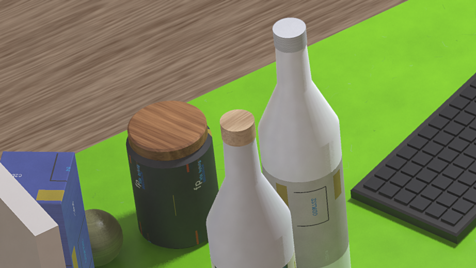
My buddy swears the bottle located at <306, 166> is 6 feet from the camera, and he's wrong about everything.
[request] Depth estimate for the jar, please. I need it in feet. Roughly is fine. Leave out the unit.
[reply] 8
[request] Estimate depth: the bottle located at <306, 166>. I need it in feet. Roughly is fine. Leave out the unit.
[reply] 8
